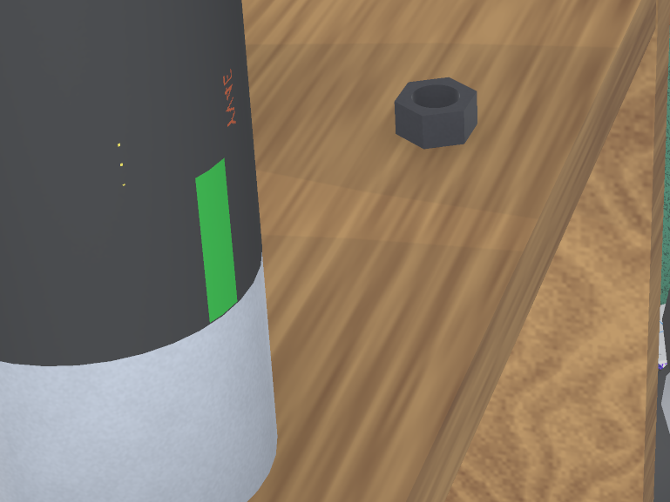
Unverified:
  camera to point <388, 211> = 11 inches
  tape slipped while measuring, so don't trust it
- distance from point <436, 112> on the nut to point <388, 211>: 1 inch
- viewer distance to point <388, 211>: 18 inches
